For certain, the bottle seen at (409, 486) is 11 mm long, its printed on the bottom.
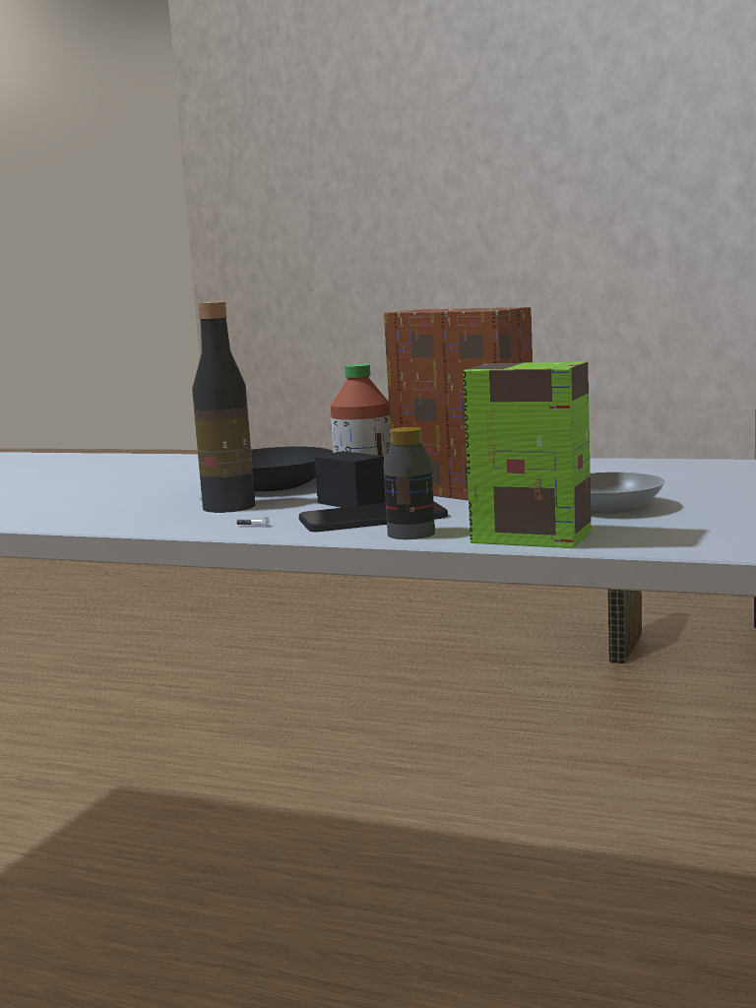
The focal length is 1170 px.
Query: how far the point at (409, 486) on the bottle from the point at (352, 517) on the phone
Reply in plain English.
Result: About 10.8 centimeters.
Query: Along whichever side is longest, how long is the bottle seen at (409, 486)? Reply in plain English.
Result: It looks closer to 10.7 centimeters, so I'd double-check that 11 mm.
